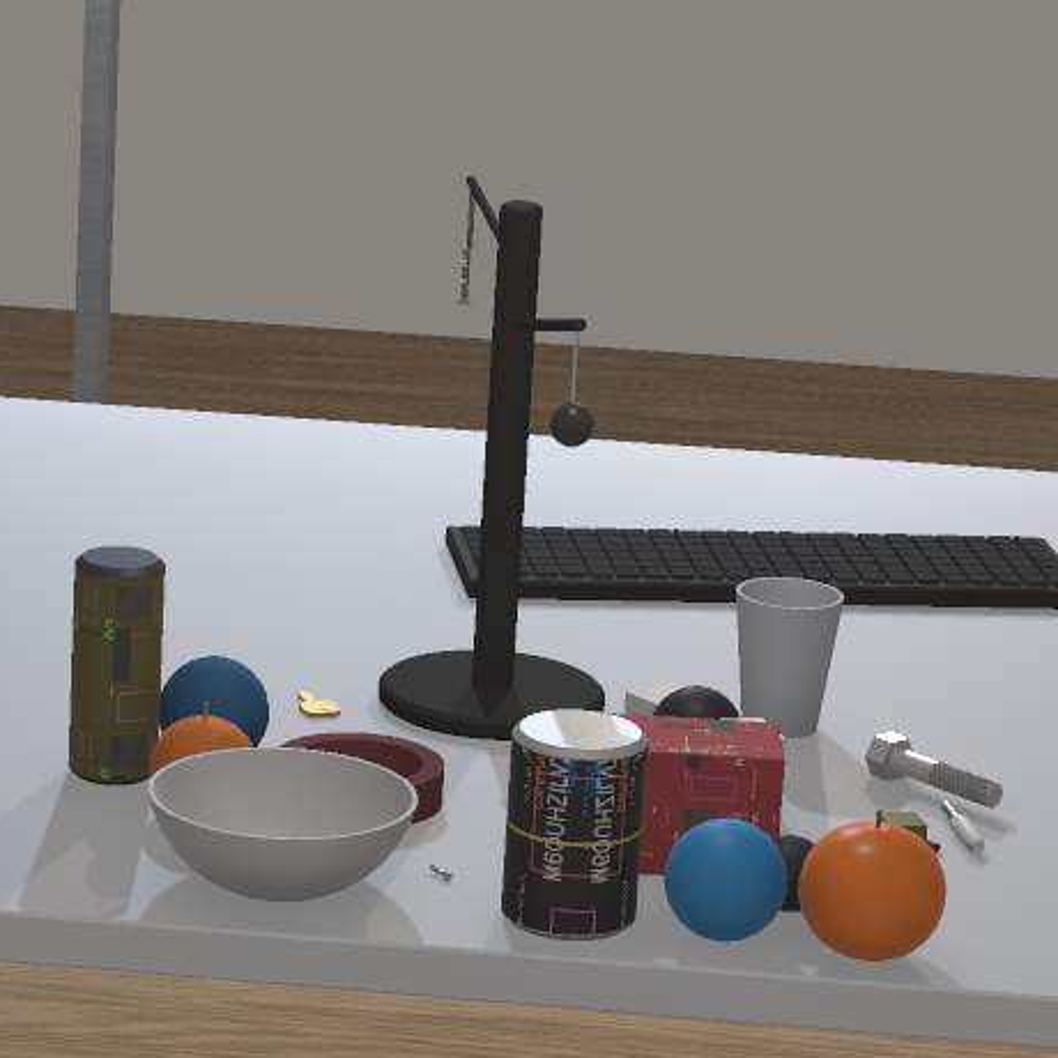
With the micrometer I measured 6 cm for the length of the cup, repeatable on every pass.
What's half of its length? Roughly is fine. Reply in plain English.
That would be 3 cm.
